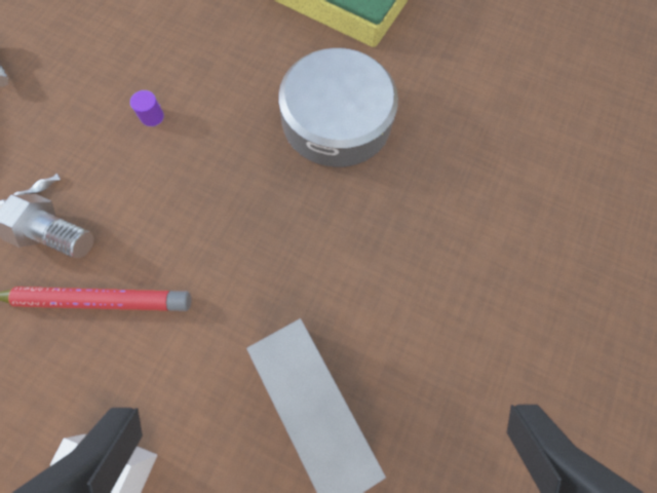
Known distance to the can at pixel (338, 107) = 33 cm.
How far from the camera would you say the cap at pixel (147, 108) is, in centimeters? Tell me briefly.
34.6 cm.
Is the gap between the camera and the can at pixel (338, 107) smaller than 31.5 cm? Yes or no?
no
